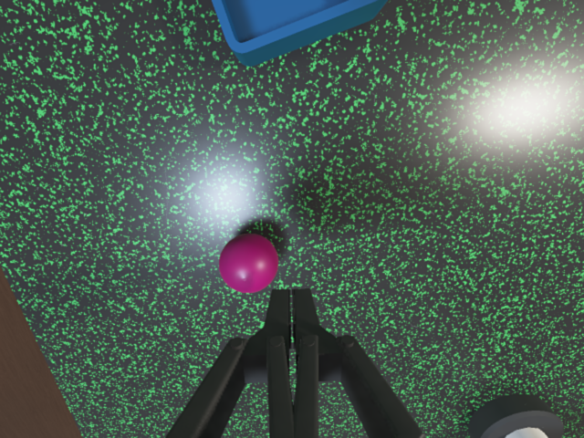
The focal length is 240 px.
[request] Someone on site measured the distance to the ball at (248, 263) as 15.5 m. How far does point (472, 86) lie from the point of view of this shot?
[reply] 15.8 centimeters
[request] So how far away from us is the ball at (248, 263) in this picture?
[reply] 15.5 m can't be right. It looks like about 15.5 centimeters.
